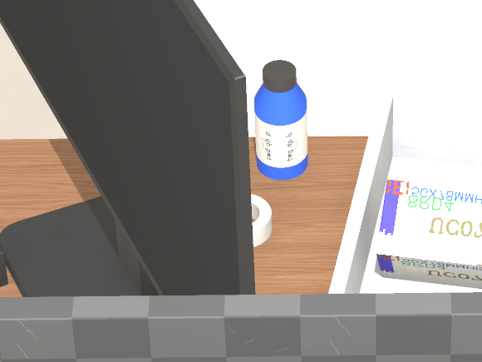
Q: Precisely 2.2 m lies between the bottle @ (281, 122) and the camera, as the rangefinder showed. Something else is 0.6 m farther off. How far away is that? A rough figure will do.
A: 2.8 m
